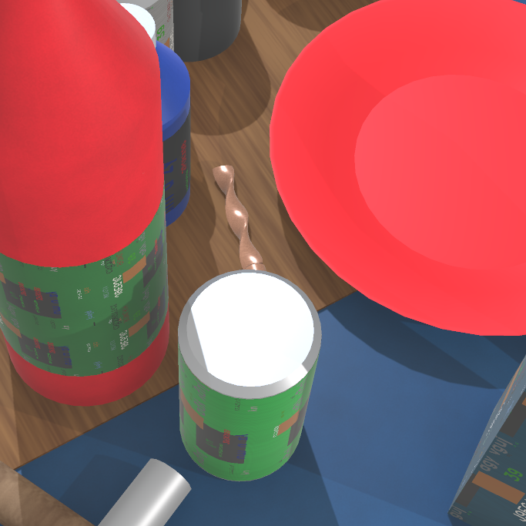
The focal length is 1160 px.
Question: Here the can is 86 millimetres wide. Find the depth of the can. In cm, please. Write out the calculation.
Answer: Real size = 8.6 cm (your figure)
Endpoints: (179, 375), (313, 375)
Apparent size = 313 - 179 = 134 px
Distance = focal length · real size / apparent size = 1160 · 8.6 / 134 = 74.4 cm
